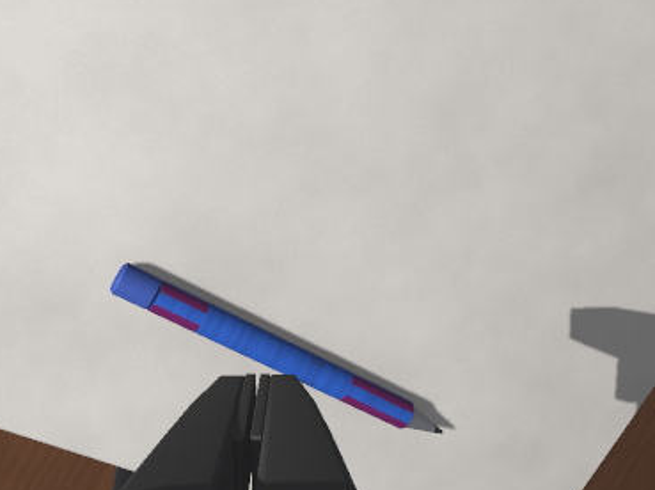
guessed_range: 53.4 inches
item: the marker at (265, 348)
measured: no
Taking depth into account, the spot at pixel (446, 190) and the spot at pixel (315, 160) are 1.9 inches apart.
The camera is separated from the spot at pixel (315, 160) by 8.6 inches.
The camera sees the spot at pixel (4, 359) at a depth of 8.7 inches.
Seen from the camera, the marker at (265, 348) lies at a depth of 8.9 inches.
